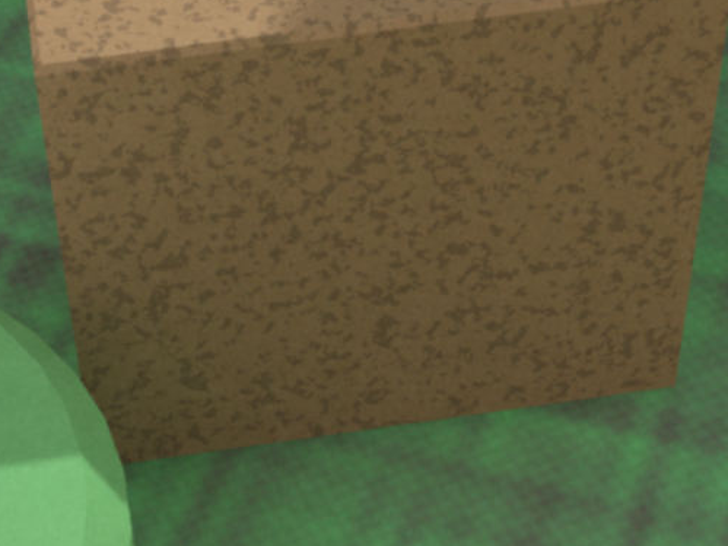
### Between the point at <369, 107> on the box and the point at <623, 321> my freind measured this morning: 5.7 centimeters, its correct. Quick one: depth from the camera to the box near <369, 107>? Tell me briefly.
24.5 centimeters from the camera.

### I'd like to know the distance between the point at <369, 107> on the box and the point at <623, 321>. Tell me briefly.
Using the given value, 5.7 centimeters.

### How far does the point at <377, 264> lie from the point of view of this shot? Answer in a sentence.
That's 26.4 centimeters.

